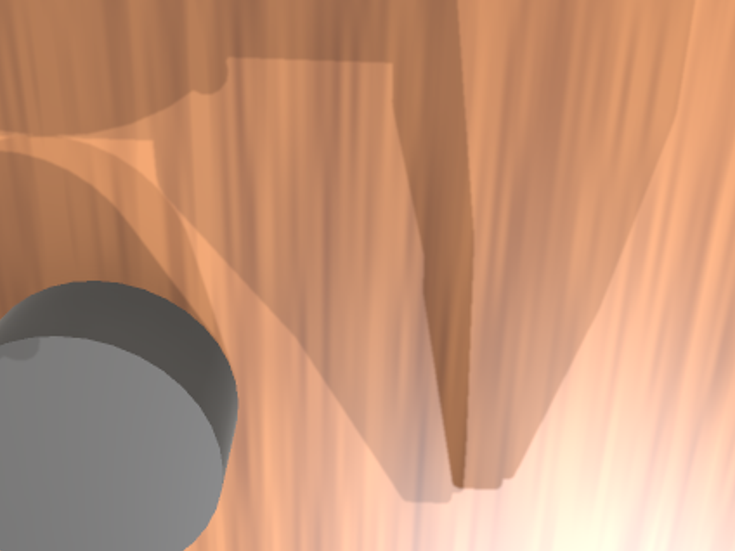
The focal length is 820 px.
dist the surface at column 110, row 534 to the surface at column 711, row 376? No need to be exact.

8 centimeters

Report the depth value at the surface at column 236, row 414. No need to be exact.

It's roughly 11 centimeters from the lens.

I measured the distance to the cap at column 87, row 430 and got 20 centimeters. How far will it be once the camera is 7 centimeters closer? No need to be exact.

Going by the figure you gave, it's 13 centimeters.

